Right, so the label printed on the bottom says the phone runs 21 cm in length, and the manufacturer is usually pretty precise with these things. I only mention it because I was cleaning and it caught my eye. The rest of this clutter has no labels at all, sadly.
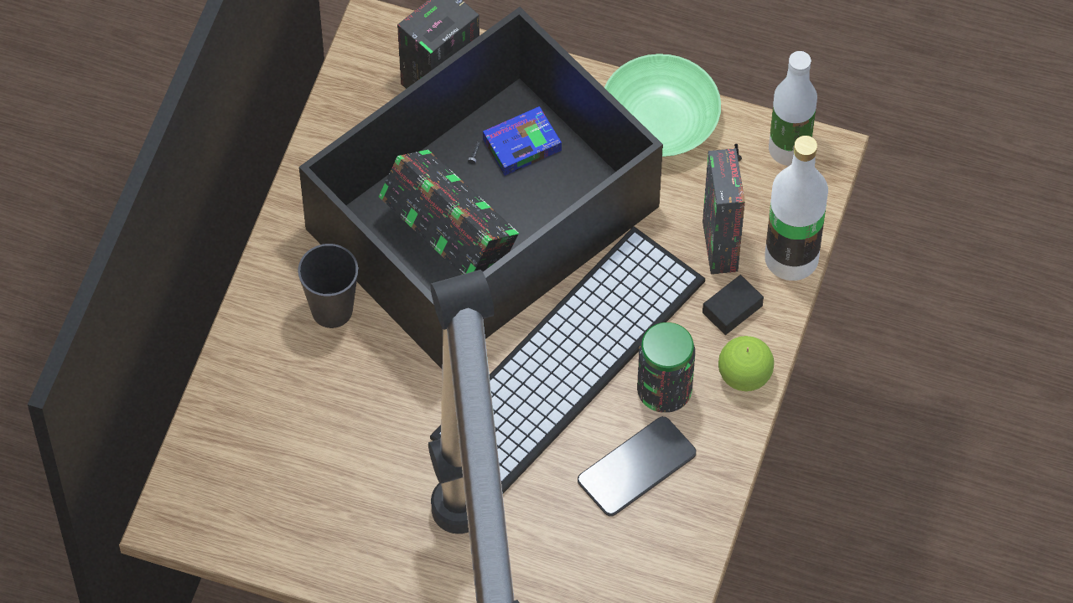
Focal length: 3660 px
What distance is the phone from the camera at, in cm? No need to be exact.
The depth is 664 cm.
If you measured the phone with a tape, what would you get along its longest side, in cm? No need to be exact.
It's 21 cm, as stated.
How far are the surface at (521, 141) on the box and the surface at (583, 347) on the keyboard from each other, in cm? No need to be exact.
It comes to 45 cm.
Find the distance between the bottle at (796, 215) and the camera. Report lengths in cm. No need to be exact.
663 cm from the camera.
